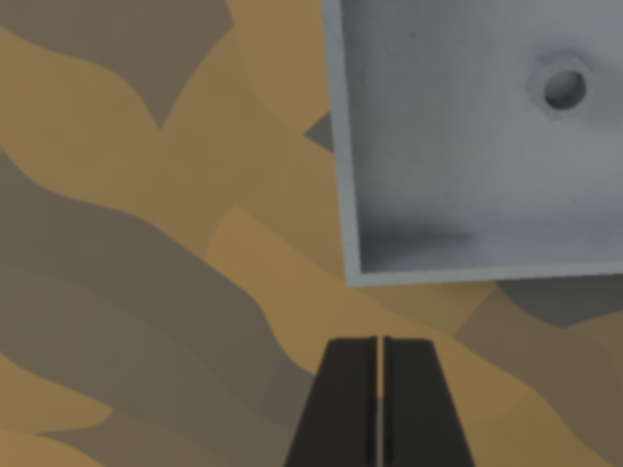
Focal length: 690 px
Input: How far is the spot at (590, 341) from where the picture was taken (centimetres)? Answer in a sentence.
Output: The depth is 18.7 centimetres.
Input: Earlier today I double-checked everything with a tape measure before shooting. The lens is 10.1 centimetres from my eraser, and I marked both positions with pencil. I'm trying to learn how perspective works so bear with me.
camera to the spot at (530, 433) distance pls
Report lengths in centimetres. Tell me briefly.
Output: Maybe 20.8 centimetres.
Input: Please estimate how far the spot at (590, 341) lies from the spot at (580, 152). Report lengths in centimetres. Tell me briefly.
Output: Estimated: 6.2 centimetres.
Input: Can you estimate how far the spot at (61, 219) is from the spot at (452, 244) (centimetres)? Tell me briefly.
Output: Around 9.6 centimetres.
